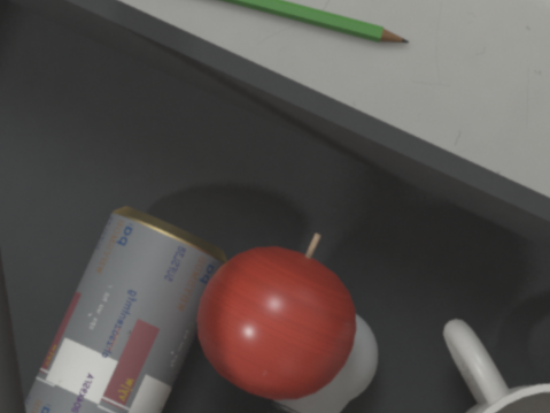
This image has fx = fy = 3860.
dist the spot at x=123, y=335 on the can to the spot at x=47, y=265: 0.07 m
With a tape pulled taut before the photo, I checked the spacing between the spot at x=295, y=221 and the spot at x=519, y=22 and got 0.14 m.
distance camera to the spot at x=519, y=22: 1.8 m
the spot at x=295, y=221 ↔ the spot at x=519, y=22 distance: 0.14 m
